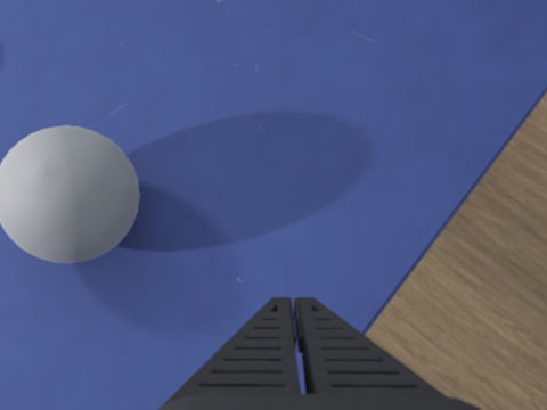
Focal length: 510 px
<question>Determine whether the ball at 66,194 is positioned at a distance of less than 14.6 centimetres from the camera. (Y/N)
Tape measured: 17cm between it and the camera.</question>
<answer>N</answer>
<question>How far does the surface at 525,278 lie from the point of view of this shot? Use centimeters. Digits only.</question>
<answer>104.6</answer>
